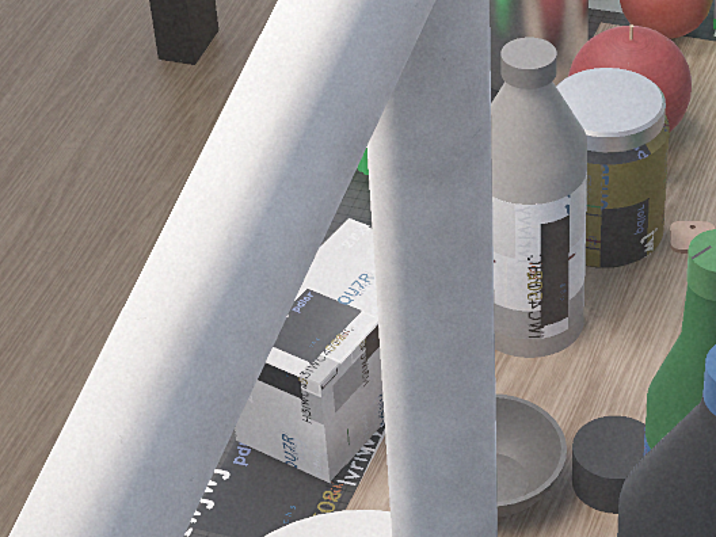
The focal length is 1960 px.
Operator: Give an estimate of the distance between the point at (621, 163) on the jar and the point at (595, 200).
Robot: 31 mm
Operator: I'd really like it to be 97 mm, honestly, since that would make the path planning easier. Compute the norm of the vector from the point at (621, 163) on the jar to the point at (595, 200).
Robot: 31 mm
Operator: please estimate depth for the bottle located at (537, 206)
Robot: 1079 mm
